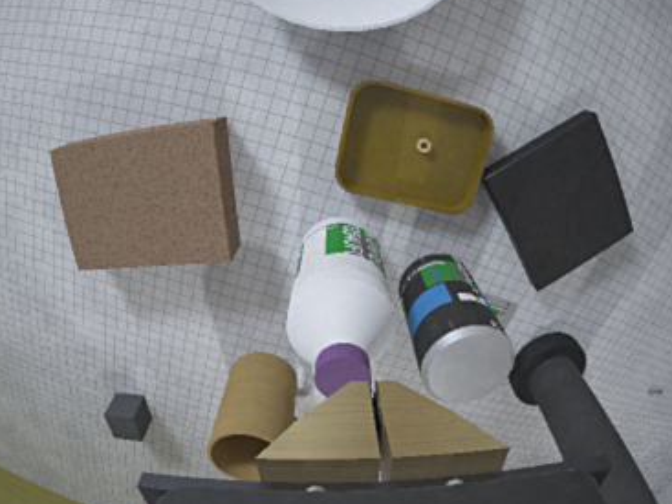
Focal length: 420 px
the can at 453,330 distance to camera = 25.1 cm
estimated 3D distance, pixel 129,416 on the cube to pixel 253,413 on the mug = 17.7 cm
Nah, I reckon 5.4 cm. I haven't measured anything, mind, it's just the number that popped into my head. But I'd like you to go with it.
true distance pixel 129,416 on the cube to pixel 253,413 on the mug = 17.7 cm
